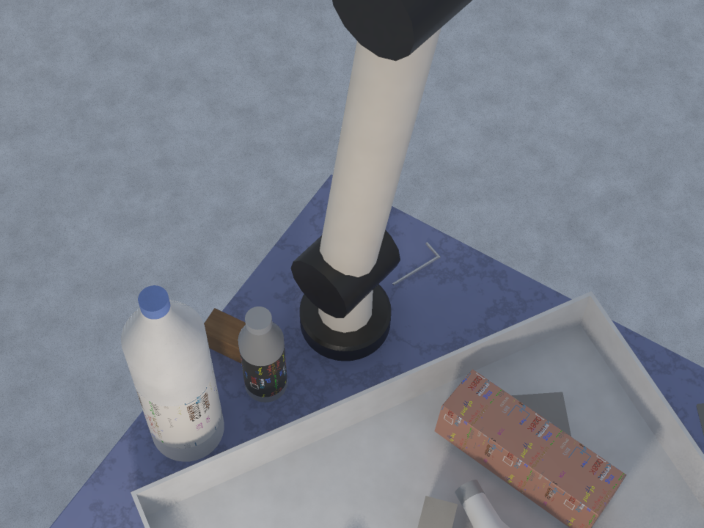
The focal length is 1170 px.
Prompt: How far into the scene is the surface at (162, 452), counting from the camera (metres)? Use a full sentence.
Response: In camera coordinates, the surface at (162, 452) has a depth of 1.39 meters.

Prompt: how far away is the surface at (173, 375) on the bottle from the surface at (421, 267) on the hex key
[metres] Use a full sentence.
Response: The distance from the surface at (421, 267) on the hex key to the surface at (173, 375) on the bottle is 0.45 meters.

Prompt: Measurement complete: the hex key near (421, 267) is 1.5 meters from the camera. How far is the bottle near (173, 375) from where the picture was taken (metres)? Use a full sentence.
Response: The camera sees the bottle near (173, 375) at a depth of 1.17 meters.

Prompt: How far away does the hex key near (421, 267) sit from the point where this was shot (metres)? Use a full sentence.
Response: Measured from the camera, the hex key near (421, 267) is 1.5 meters away.

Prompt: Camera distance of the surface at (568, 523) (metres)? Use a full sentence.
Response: The surface at (568, 523) has a depth from the camera of 1.31 meters.

